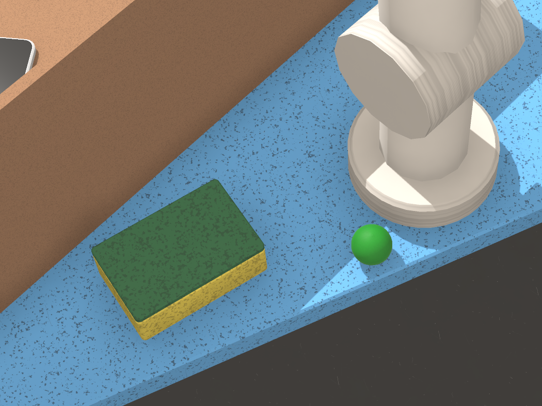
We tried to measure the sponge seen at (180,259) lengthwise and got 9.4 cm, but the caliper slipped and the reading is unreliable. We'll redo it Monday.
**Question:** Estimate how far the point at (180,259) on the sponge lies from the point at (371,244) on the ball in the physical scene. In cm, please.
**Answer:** 14.9 cm

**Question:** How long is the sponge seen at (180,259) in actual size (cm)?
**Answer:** 11.8 cm

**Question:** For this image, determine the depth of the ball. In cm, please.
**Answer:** 112.3 cm

